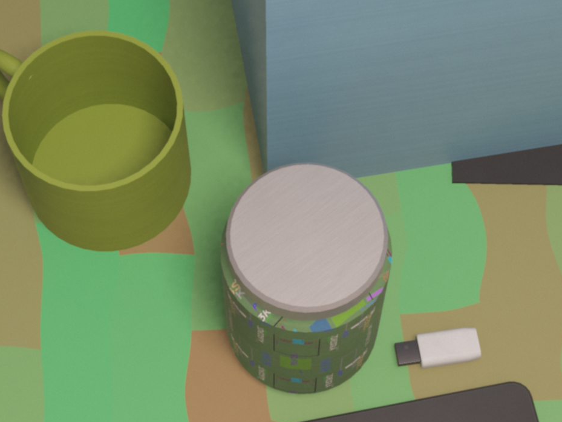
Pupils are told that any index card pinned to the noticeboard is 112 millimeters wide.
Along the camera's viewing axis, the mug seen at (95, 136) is 823 millimeters out.
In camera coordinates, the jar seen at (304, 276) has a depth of 660 millimeters.
